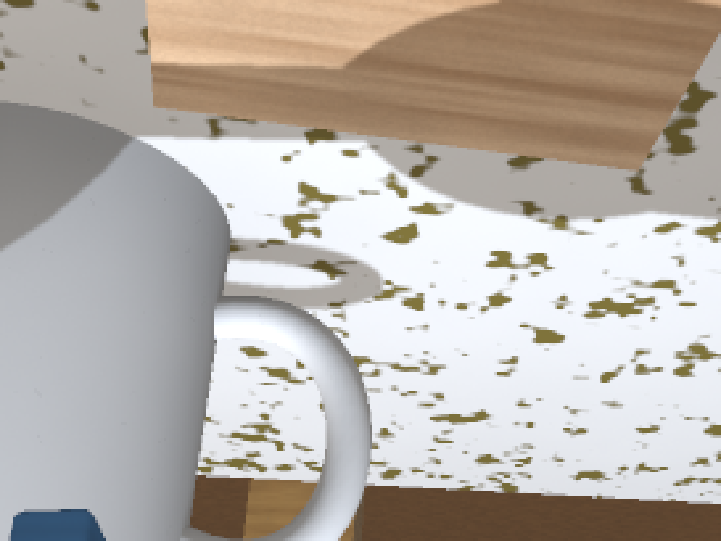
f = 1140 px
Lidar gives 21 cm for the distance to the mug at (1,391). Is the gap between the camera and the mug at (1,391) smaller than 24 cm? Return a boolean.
True

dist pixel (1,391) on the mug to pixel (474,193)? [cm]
11

